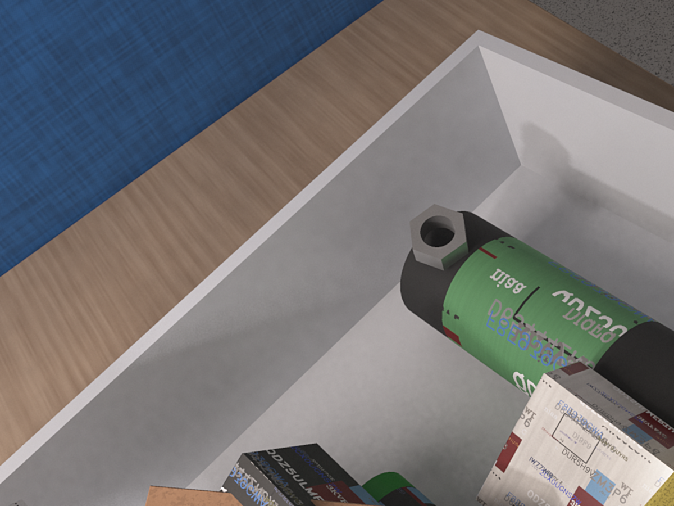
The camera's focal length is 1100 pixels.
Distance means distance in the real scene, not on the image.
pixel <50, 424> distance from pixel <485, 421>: 0.261 meters
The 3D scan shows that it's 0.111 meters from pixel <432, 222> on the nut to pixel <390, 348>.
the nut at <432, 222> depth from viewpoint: 0.664 meters
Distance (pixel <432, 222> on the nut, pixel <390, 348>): 0.111 meters
